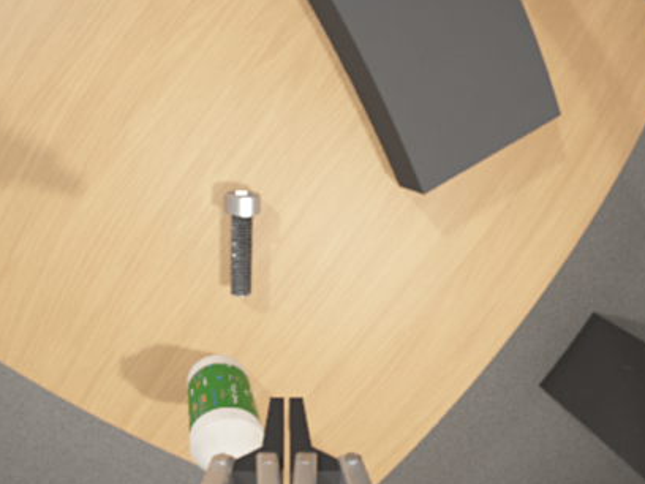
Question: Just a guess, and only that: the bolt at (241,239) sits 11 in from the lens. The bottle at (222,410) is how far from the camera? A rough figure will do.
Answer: 13 in from the camera.

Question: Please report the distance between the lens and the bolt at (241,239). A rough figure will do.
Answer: Looks like 14 in.

